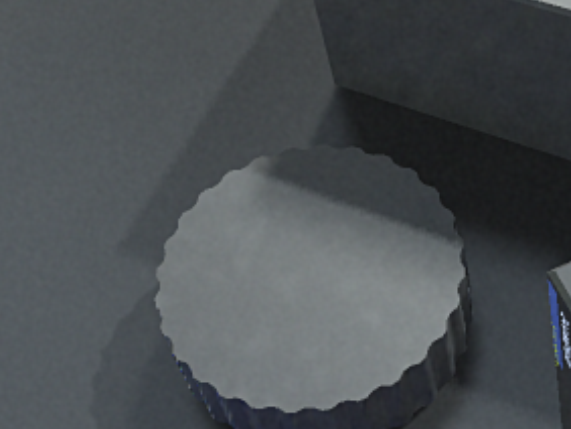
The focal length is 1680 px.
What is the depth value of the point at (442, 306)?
279 millimeters
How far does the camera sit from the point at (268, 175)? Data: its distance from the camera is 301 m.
301 m can't be right. It looks like about 301 millimeters.
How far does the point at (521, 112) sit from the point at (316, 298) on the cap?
53 millimeters
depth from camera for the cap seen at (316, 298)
285 millimeters
